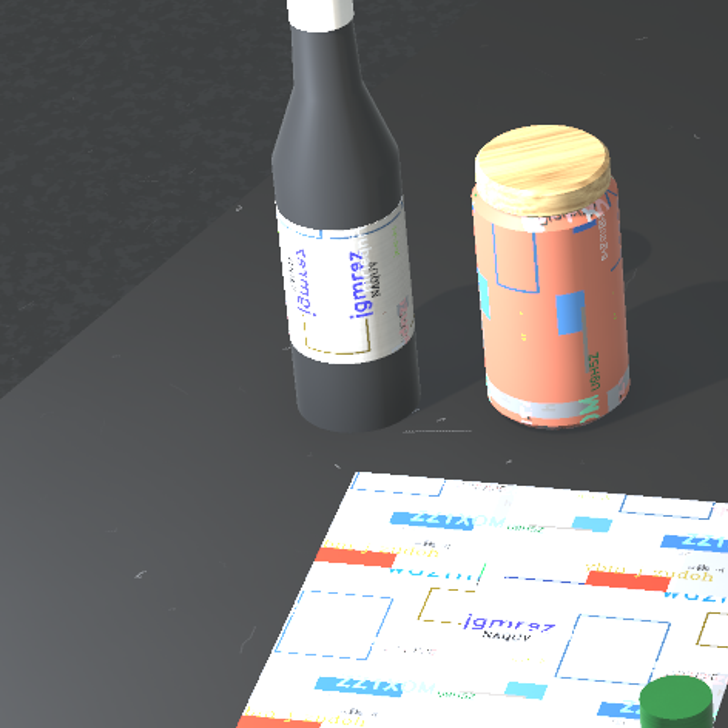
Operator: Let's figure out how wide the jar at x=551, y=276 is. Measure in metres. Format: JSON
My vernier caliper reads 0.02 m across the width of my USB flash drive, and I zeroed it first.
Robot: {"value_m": 0.07}
